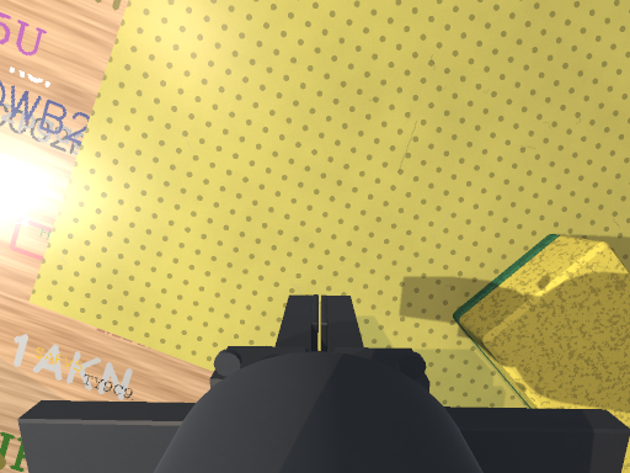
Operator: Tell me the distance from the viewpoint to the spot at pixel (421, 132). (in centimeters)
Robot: 15.5 centimeters.
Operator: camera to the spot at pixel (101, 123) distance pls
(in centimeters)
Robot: 15 centimeters.
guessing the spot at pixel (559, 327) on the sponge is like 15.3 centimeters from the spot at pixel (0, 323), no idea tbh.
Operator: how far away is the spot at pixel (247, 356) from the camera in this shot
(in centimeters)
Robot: 7.1 centimeters.
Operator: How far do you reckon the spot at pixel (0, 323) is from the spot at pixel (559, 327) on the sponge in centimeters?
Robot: 28.8 centimeters.
